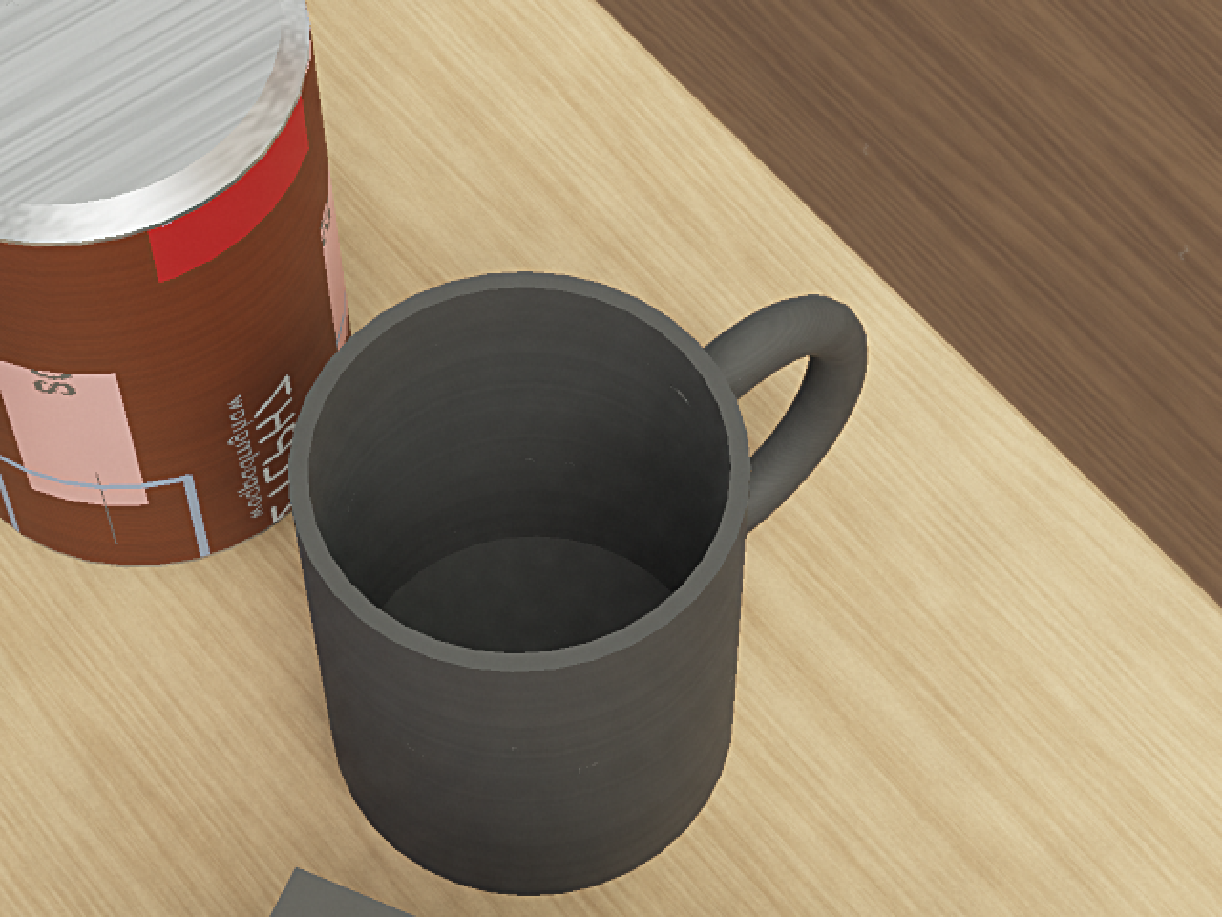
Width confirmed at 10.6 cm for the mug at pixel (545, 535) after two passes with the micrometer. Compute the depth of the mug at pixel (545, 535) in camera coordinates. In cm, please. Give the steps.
Actual span = 10.6 cm (as stated)
Edges: (288, 460), (740, 625)
Span in the image = √((740 - 288)² + (625 - 460)²) = 481 px
Focal length ≈ 3230 px
Depth = focal length × actual span / span in the image = 3230 × 10.6 / 481 = 71.2 cm
